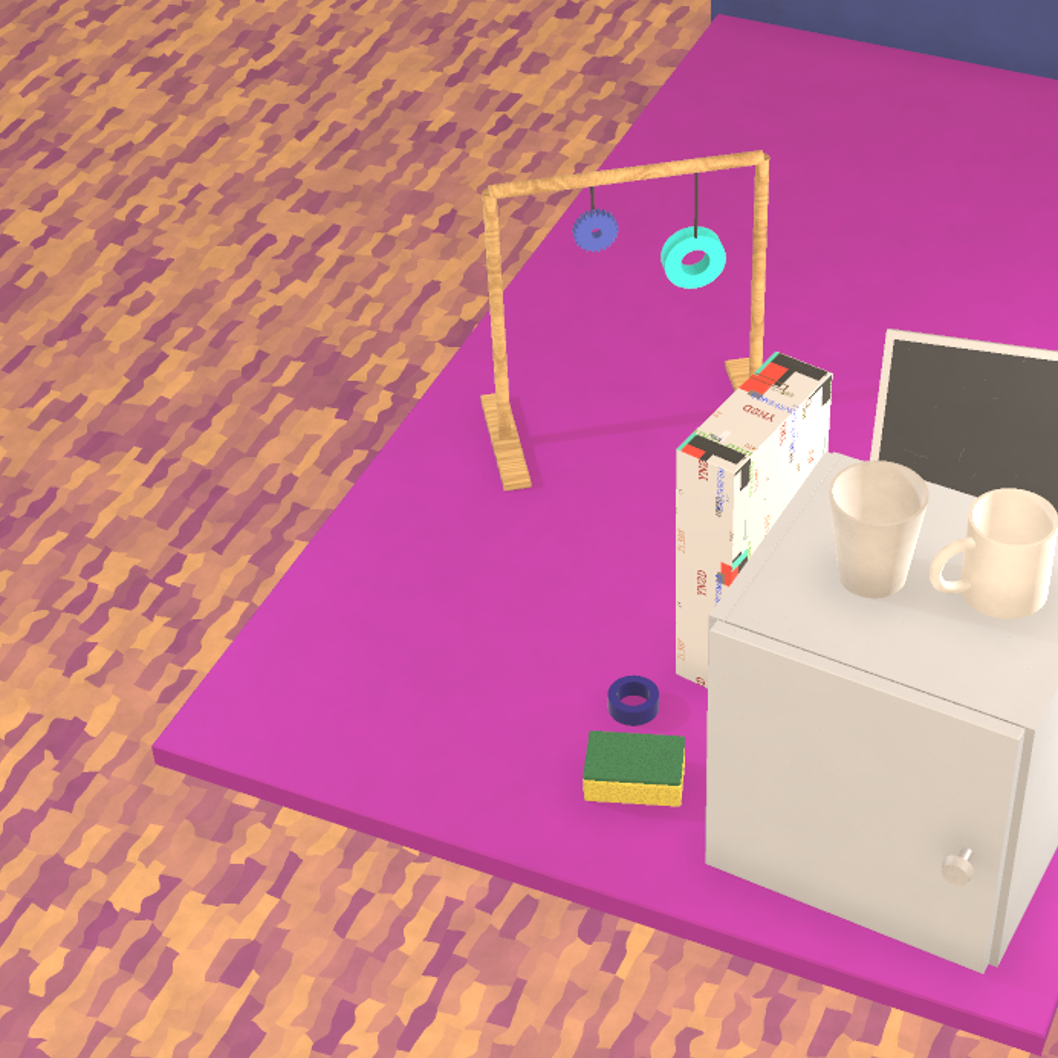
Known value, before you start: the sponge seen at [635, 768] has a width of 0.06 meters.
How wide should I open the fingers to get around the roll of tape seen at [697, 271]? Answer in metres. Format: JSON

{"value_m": 0.06}

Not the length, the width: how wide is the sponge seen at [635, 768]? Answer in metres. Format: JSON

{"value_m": 0.06}

